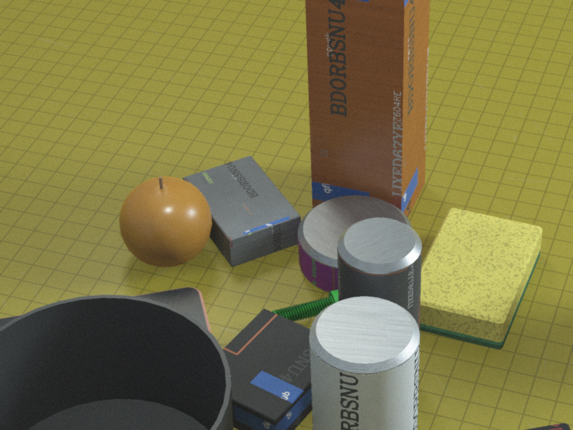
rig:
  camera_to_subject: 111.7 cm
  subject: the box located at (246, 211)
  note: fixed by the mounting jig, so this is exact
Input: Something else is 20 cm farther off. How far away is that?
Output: 131.7 cm
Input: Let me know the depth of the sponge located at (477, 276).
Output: 104.9 cm
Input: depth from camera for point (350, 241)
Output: 92 cm
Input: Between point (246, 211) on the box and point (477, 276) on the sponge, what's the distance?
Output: 18.6 cm
